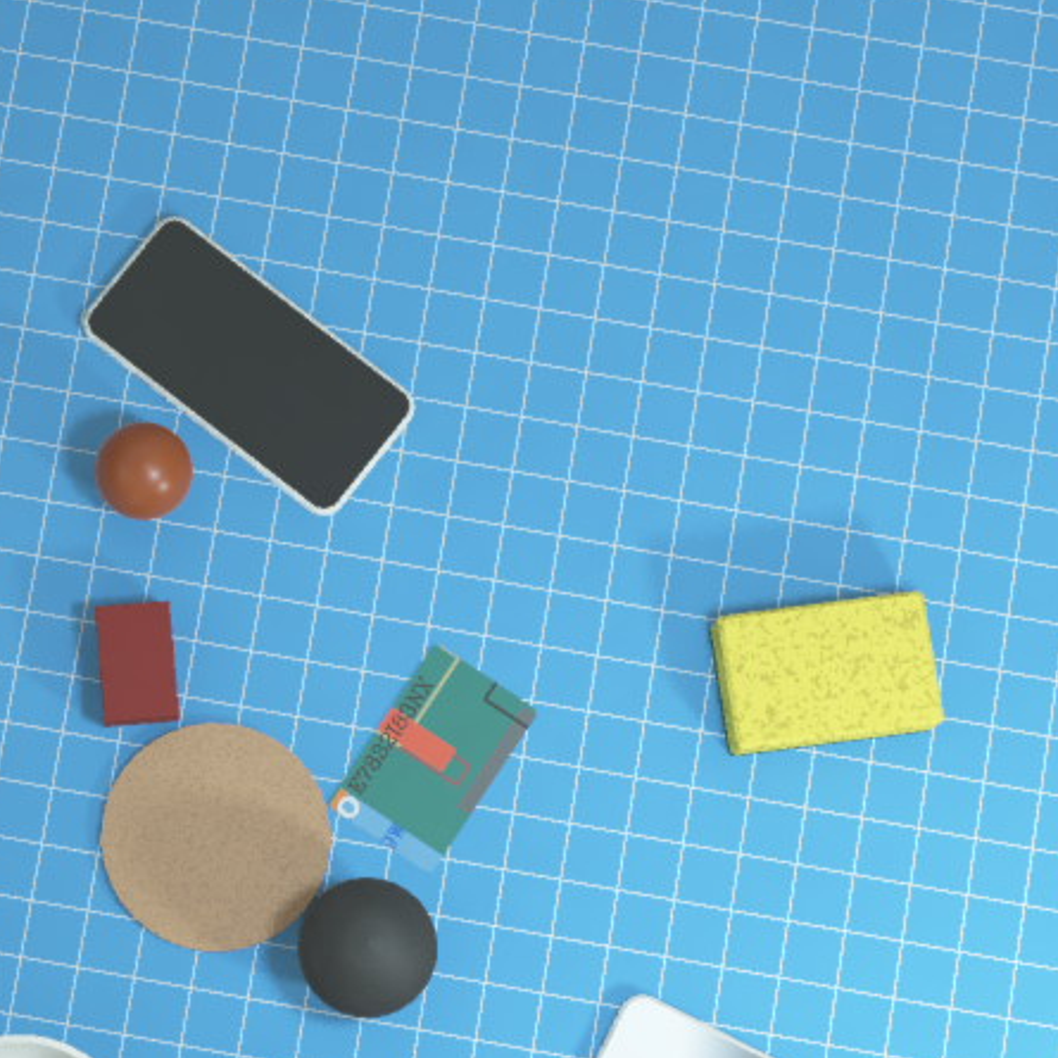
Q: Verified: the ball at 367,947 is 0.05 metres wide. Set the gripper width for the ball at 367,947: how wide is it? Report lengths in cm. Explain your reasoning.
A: Actual size = 5.0 cm (your figure)
Answer: 5.0 cm
